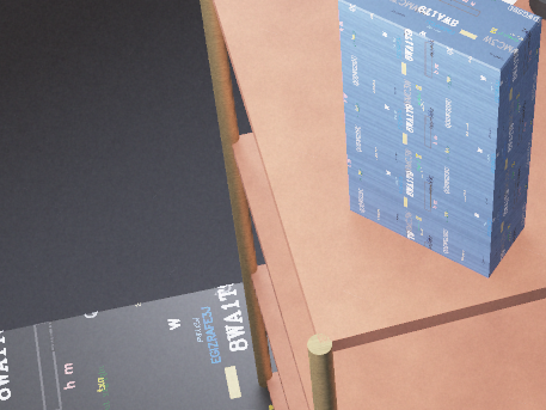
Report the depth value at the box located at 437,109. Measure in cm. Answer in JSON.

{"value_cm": 80.5}

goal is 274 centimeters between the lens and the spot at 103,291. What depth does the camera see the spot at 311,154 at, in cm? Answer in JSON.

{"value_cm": 95.2}

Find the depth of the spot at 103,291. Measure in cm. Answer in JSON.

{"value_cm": 251.3}

